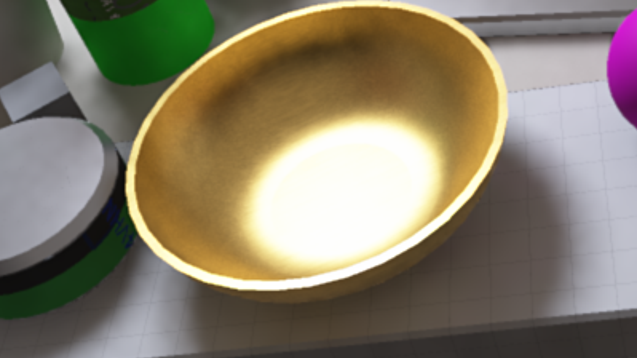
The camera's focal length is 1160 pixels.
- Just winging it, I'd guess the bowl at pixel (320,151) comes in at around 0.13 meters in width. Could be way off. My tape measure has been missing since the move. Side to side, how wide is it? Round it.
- It measures about 0.14 meters.
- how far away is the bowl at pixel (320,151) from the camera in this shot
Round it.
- The bowl at pixel (320,151) sits about 0.48 meters away.
